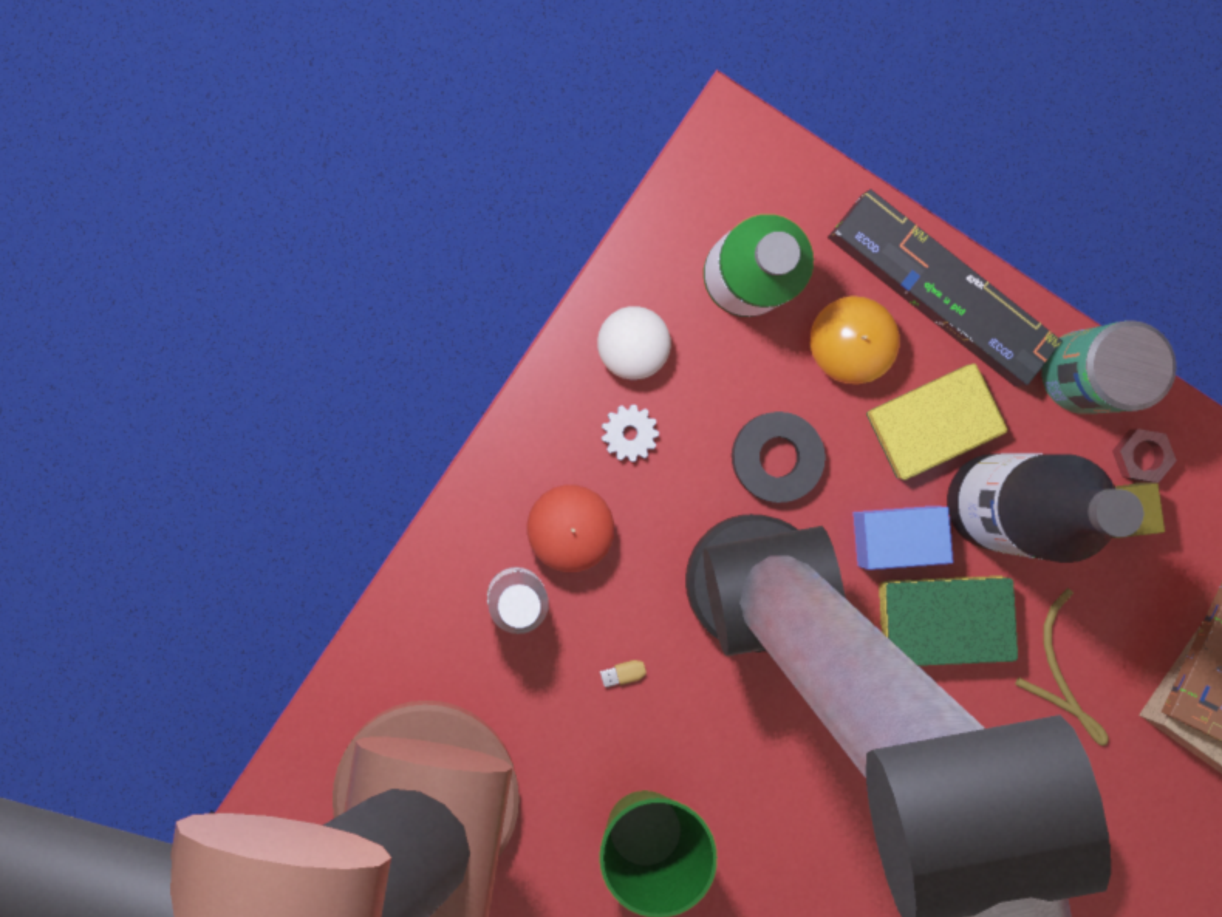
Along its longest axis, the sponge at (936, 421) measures 0.09 metres.
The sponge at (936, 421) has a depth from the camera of 1.53 metres.
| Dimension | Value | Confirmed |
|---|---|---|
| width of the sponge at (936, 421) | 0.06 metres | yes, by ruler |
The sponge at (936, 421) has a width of 0.06 metres.
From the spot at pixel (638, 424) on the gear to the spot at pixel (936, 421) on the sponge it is 0.23 metres.
